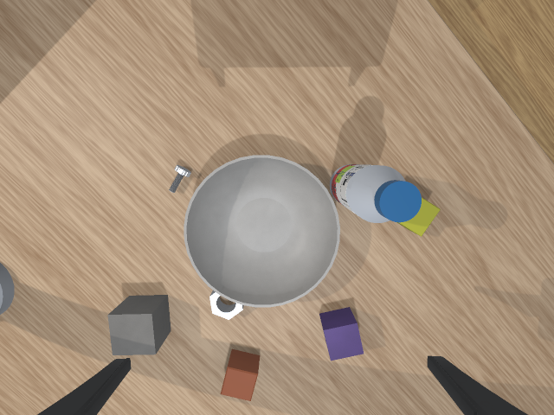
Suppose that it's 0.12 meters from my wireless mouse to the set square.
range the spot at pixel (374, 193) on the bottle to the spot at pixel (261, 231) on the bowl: 0.18 meters
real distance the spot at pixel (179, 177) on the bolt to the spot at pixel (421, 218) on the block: 0.28 meters
